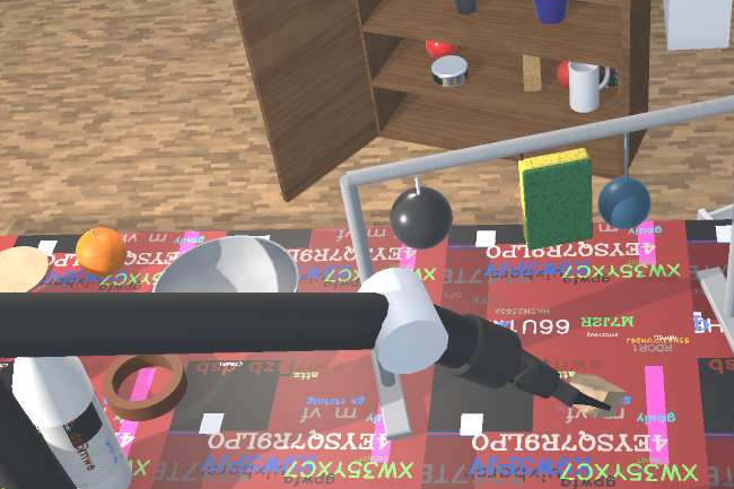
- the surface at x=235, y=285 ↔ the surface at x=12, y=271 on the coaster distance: 13 in
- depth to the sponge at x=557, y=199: 49 in
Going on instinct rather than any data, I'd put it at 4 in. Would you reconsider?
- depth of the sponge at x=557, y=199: 49 in
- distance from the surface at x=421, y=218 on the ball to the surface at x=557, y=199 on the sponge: 6 in
